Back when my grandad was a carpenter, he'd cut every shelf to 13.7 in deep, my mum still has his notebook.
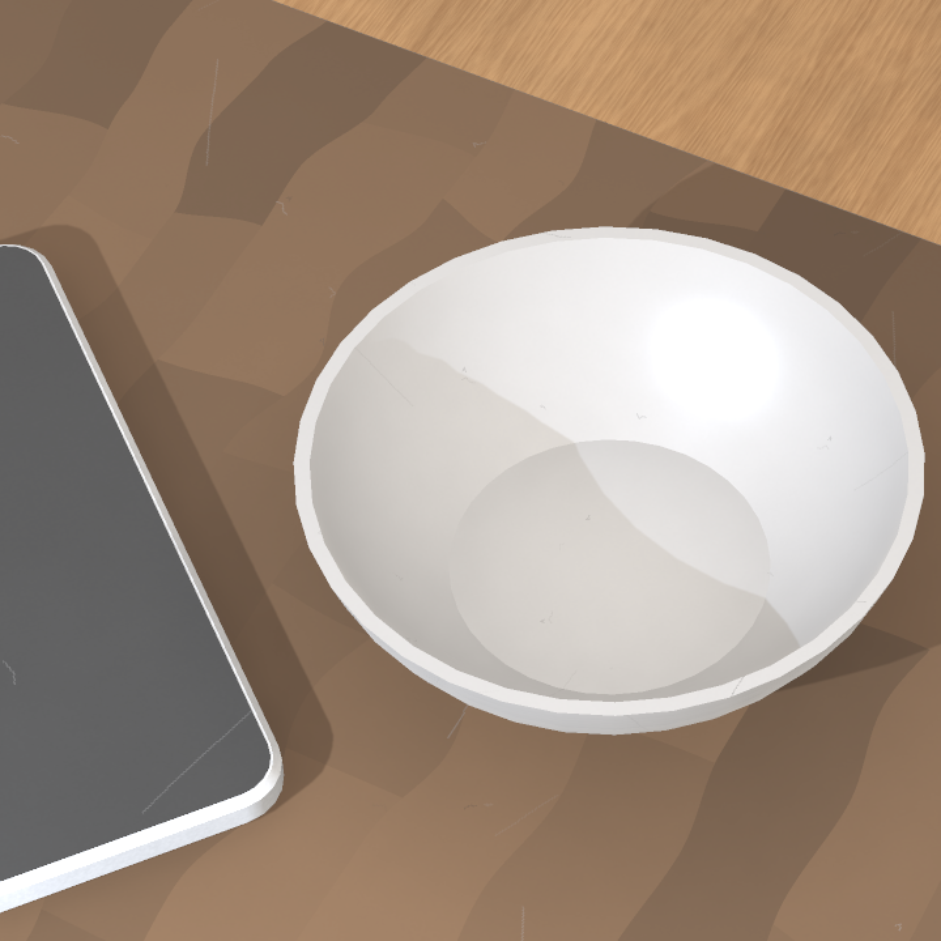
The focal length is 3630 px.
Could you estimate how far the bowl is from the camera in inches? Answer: 28.5 in
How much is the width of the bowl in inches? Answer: 4.6 in
